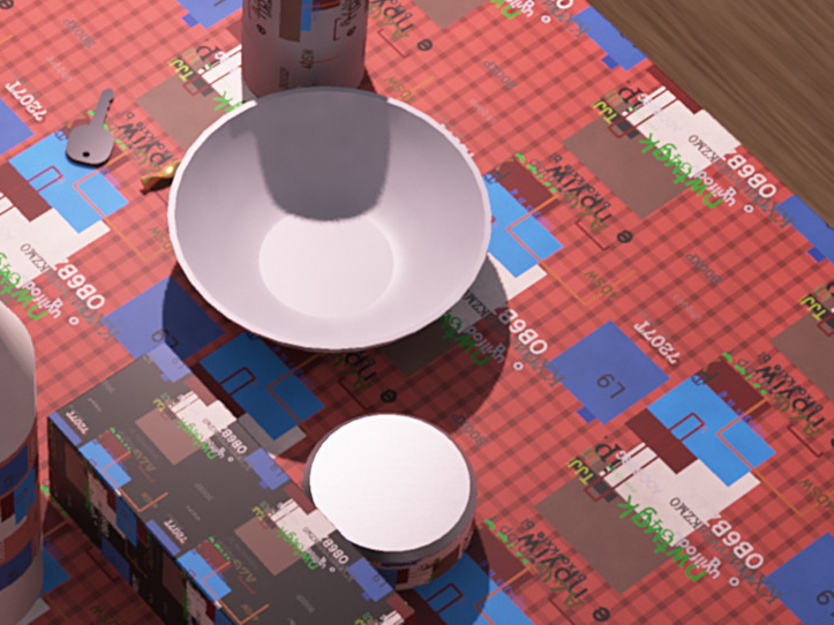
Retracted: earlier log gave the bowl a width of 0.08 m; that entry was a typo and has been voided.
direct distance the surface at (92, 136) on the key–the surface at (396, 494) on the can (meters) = 0.28
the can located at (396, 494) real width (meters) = 0.09
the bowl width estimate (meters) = 0.16
